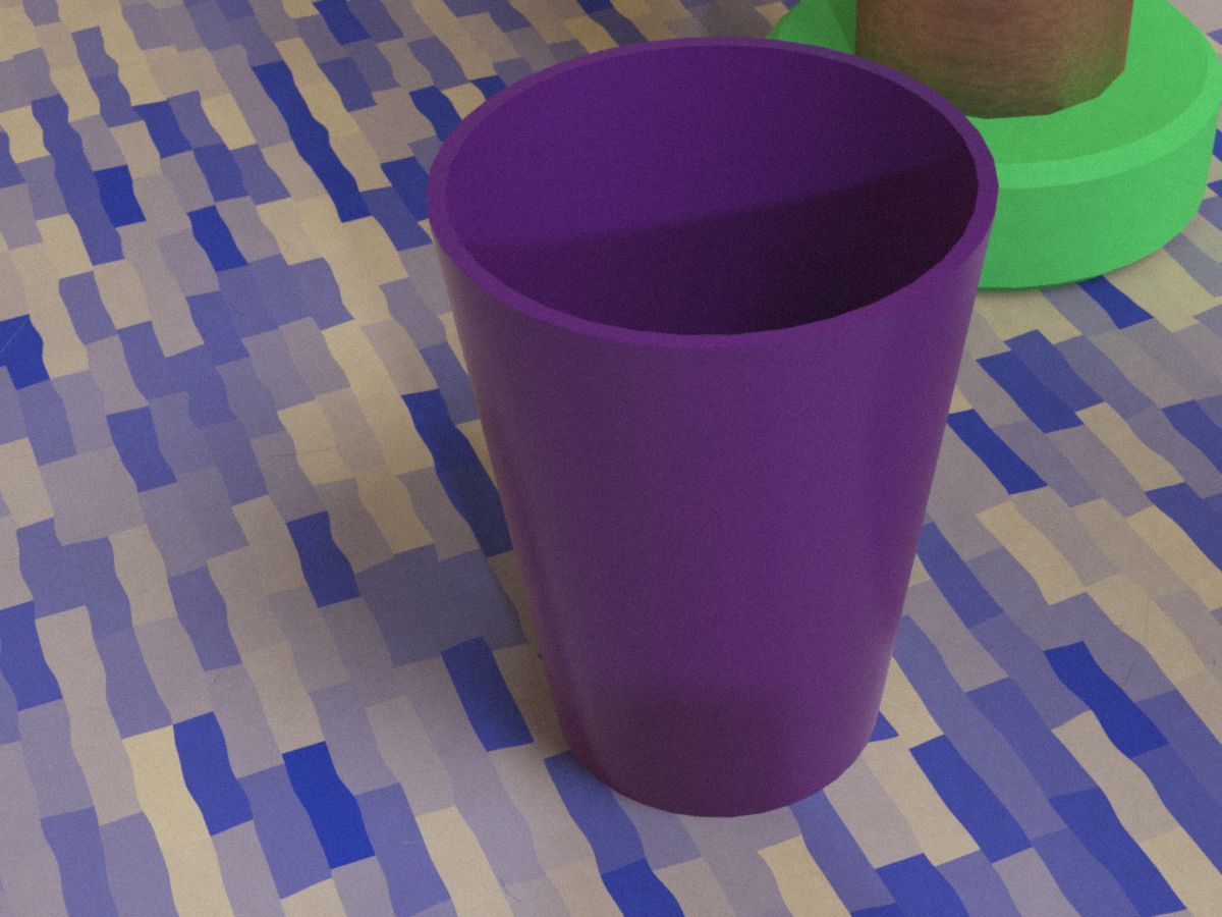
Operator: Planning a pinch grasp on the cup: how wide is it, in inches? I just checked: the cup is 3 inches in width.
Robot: 3 inches
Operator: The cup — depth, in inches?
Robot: 11.6 inches
